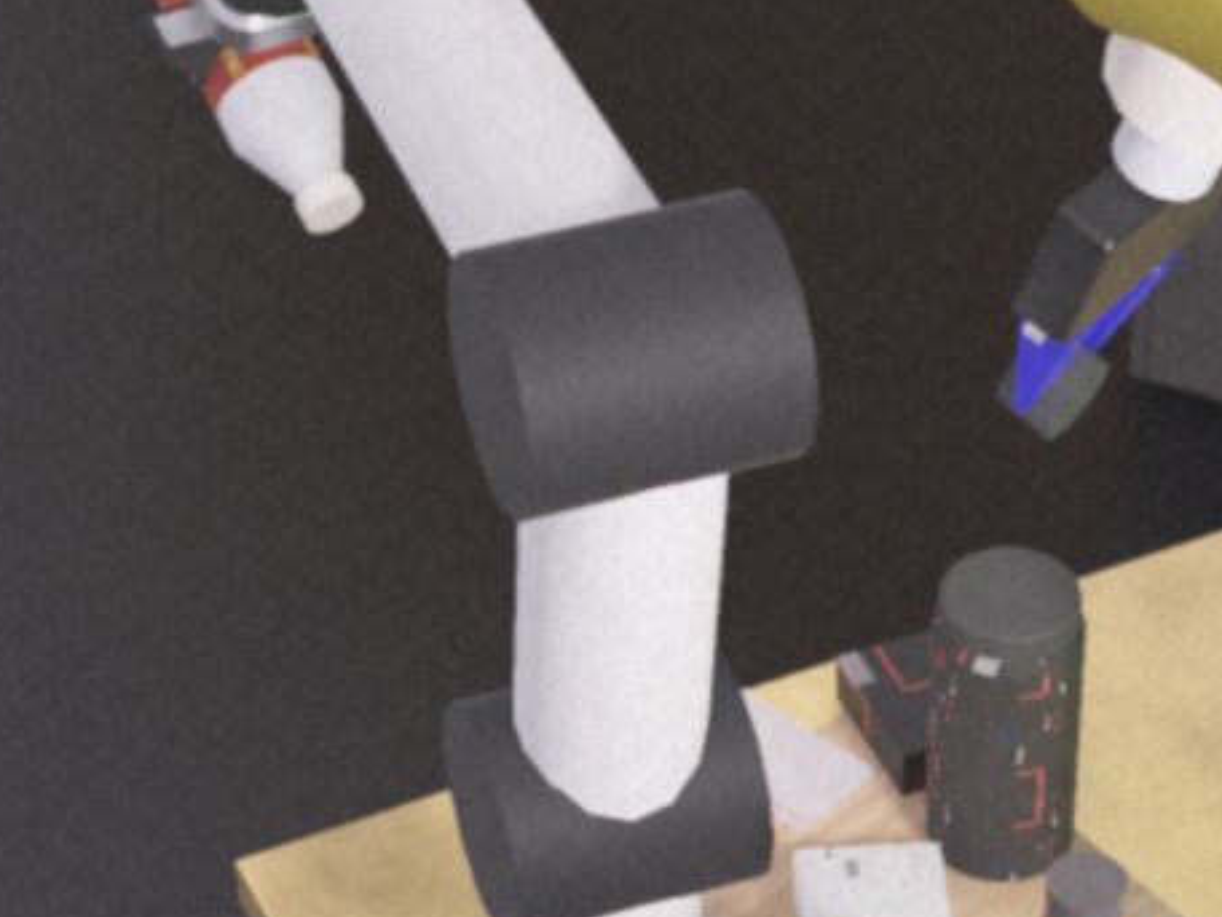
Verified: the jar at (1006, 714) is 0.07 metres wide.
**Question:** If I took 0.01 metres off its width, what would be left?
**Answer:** That comes to 0.06 metres.

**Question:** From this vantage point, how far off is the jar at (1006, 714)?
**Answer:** It's 2.17 metres away.

